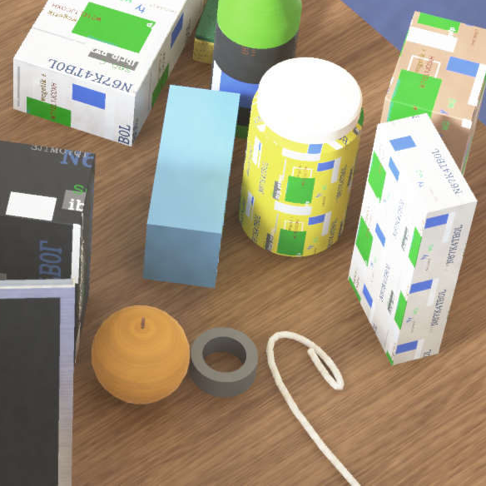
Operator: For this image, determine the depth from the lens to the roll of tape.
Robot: 1.51 m.
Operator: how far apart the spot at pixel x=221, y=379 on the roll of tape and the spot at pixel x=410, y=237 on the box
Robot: 0.17 m.
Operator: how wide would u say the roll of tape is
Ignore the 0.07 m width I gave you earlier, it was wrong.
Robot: 0.05 m.
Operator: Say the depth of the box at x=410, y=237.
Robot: 1.46 m.
